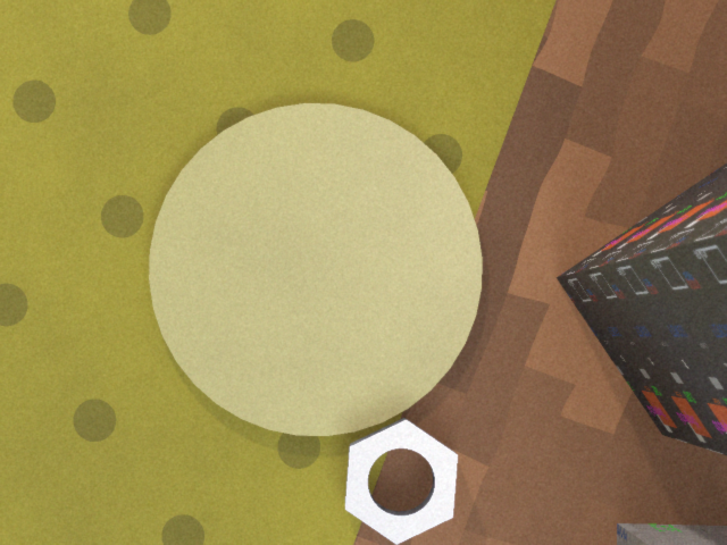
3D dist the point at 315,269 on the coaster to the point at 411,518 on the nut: 81 mm
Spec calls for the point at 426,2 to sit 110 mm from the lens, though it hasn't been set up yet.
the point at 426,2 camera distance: 647 mm
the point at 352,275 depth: 639 mm
